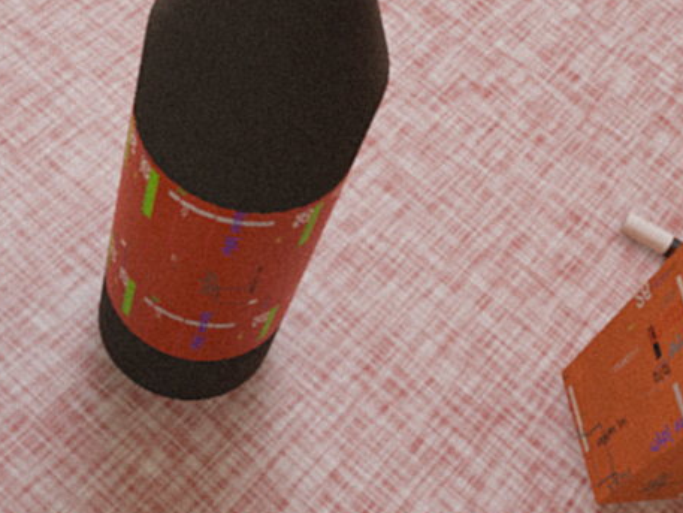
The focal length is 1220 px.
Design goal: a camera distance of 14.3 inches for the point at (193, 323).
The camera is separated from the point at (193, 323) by 17.6 inches.
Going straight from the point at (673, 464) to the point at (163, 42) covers 10.7 inches.
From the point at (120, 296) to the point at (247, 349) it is 2.1 inches.
